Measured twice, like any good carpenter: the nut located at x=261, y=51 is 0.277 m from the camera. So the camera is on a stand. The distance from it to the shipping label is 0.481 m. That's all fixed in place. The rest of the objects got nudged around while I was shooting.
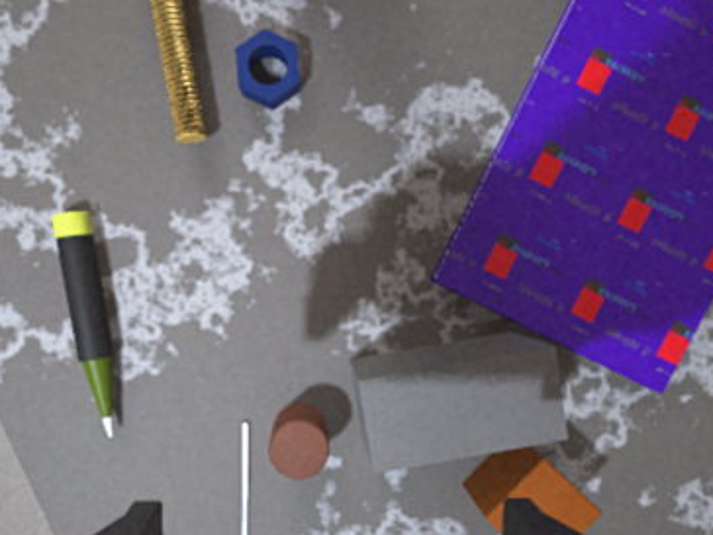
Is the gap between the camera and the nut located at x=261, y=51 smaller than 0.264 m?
No
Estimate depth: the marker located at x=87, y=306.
Approximately 0.26 m
